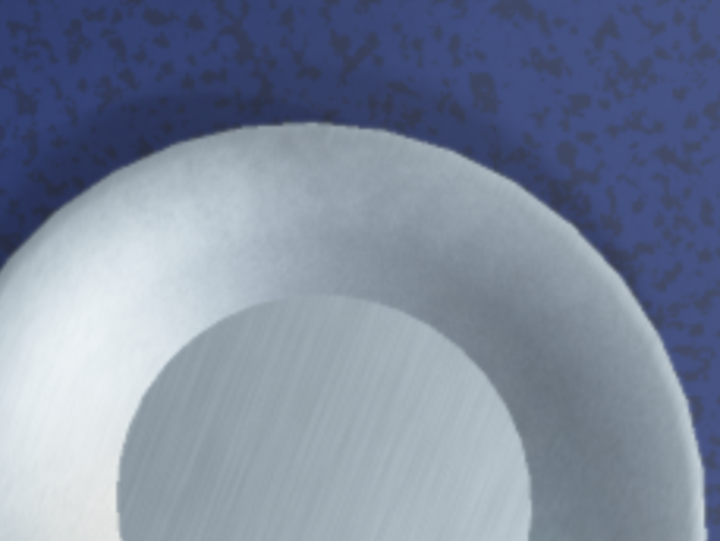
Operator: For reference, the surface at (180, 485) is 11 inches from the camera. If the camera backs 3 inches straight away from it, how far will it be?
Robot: 14 inches
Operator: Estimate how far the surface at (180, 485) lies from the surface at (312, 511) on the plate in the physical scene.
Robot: about 1.1 inches
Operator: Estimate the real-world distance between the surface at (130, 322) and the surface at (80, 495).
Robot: about 1.5 inches
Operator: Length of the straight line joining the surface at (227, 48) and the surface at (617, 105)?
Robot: about 3.1 inches
